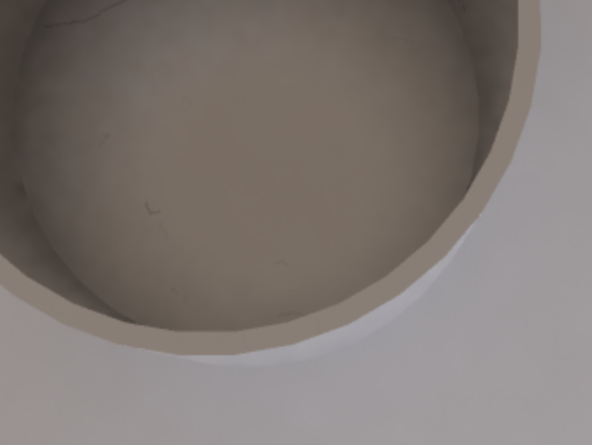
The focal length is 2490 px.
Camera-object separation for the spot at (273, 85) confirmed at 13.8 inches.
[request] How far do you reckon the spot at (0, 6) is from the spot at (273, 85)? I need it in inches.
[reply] approximately 1.8 inches
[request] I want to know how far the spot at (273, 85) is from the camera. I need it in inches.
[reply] 13.8 inches
